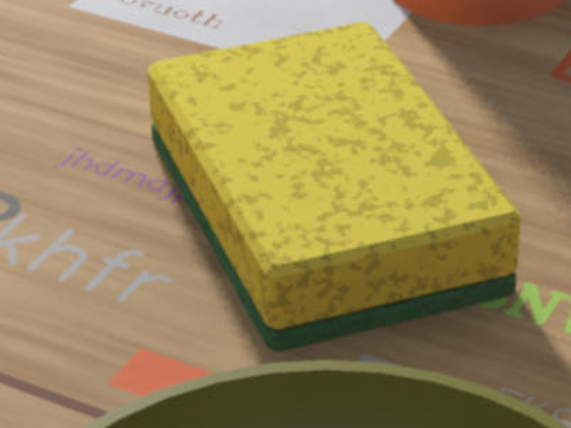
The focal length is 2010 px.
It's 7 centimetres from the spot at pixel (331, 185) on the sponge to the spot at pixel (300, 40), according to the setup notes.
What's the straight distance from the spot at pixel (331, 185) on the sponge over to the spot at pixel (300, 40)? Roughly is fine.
7 centimetres, going by the figure you gave.
